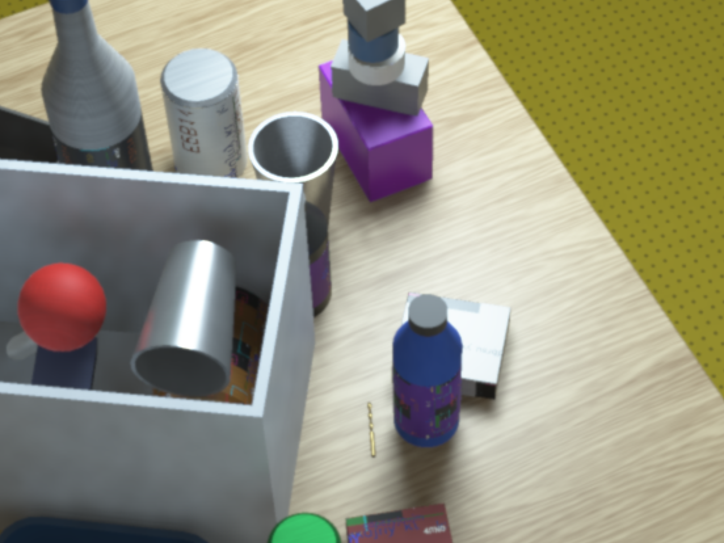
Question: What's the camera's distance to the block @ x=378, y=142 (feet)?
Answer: about 5 feet

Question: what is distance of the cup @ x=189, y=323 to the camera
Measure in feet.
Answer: about 4.2 feet

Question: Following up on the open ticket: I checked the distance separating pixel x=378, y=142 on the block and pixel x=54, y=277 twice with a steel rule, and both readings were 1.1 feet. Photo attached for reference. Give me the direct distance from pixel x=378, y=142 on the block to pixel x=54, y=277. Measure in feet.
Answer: 1.1 feet

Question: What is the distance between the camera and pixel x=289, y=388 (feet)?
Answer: about 4.5 feet

